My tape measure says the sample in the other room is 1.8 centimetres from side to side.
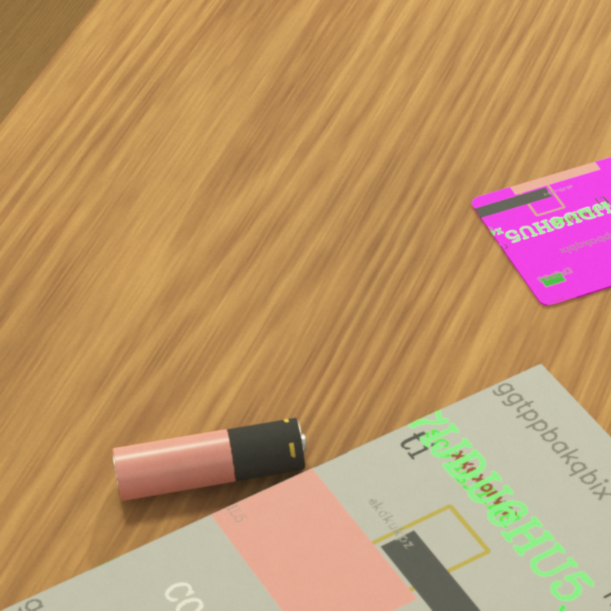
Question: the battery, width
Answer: 1.4 centimetres

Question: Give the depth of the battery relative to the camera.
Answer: 60.7 centimetres

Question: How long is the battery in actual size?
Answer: 5 centimetres

